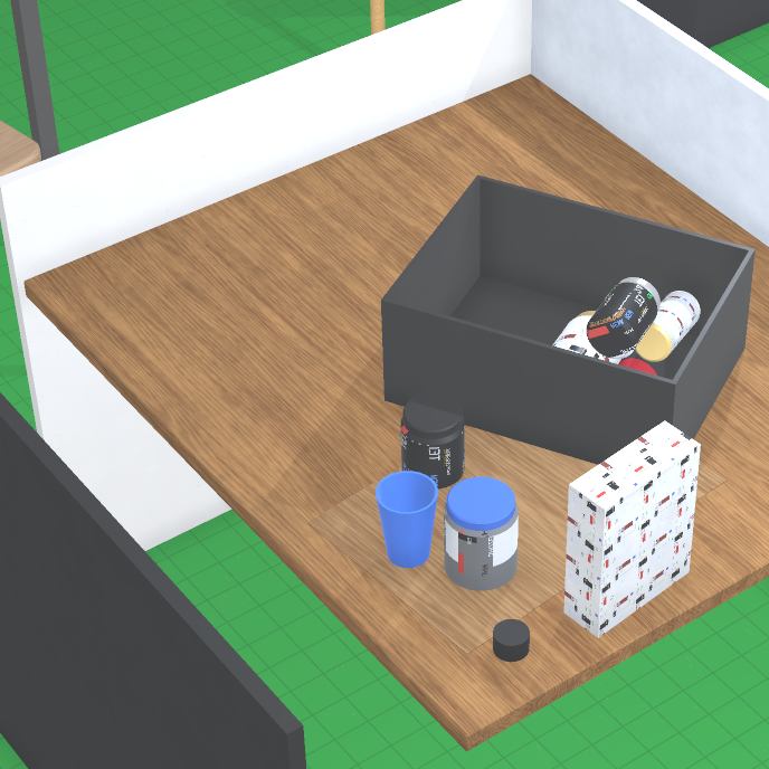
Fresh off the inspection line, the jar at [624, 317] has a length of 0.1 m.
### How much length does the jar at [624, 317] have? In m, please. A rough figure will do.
0.1 m.

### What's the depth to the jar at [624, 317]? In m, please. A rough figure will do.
~2.5 m.

